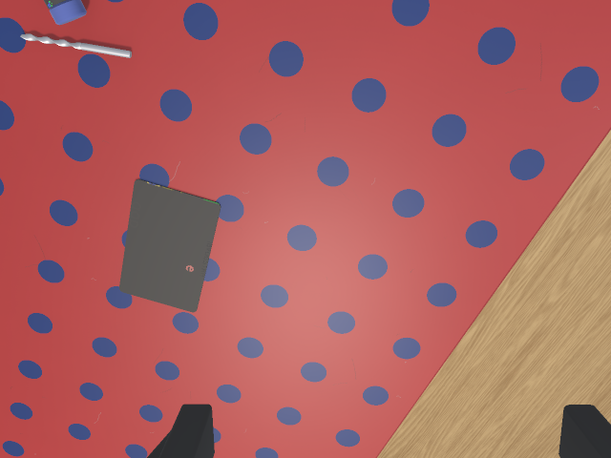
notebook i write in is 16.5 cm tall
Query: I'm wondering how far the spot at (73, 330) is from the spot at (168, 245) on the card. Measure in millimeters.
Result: 108
